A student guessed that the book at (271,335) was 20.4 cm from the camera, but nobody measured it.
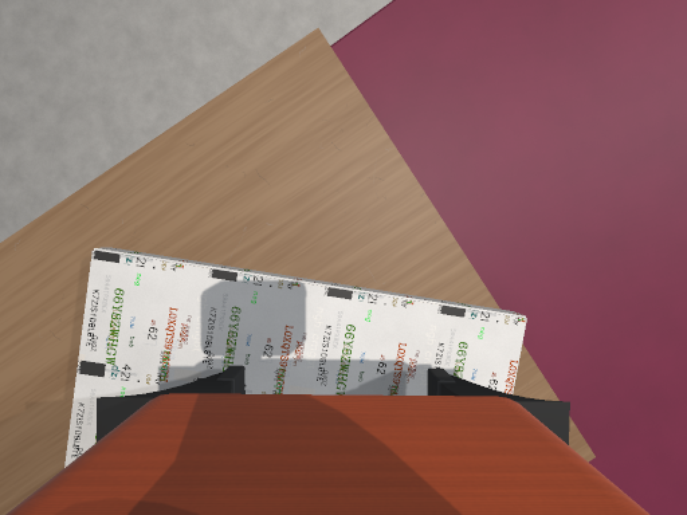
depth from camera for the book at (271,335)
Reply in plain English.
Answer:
Its depth is about 15.9 cm.
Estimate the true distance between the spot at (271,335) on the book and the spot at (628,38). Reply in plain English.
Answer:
It's about 25.1 cm.
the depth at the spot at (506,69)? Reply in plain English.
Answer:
Estimated at 17 cm.
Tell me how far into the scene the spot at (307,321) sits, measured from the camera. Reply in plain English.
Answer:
Approximately 15.9 cm.
